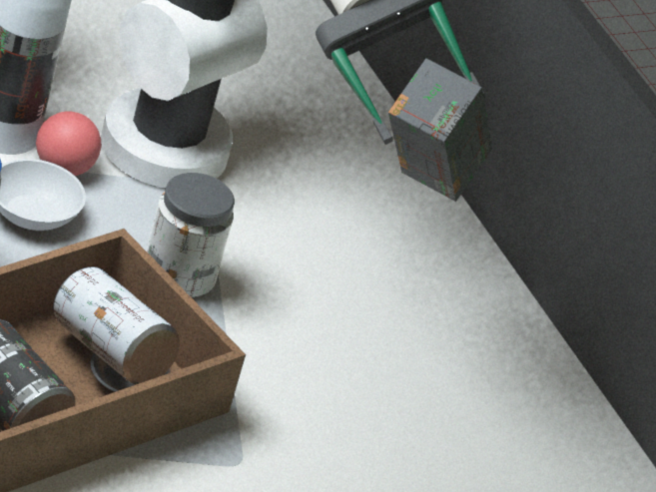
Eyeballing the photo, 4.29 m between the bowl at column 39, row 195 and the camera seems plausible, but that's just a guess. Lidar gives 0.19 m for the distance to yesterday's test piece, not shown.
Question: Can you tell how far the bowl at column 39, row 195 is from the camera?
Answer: 3.56 m

